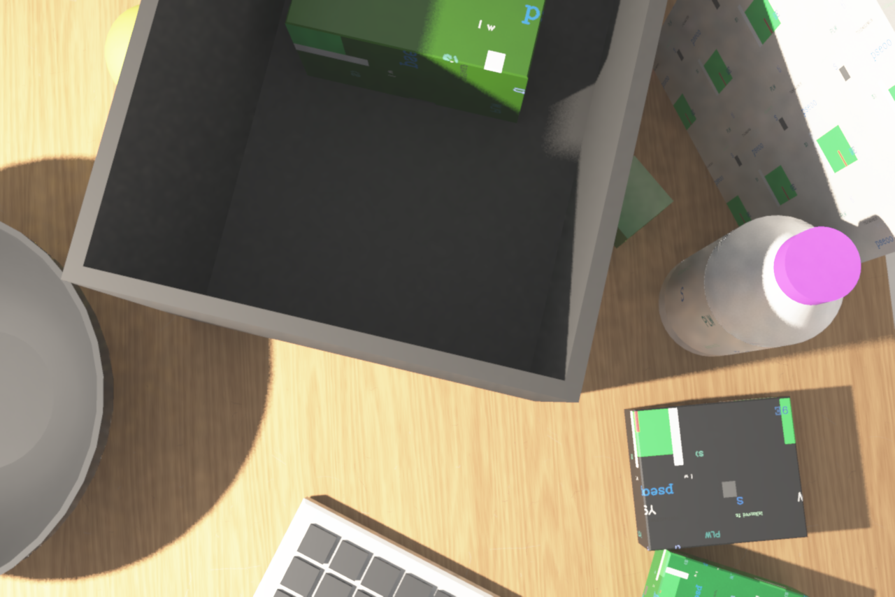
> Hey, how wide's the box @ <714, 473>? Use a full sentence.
The box @ <714, 473> measures 0.086 m across.
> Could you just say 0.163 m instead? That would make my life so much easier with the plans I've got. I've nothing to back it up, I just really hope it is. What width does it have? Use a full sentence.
Edge to edge, the box @ <714, 473> spans 0.086 m.
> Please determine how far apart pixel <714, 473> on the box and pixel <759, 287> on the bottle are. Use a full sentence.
Between pixel <714, 473> on the box and pixel <759, 287> on the bottle, the distance is 0.132 m.
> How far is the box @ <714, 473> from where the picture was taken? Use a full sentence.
Seen from the camera, the box @ <714, 473> lies at a depth of 0.473 m.
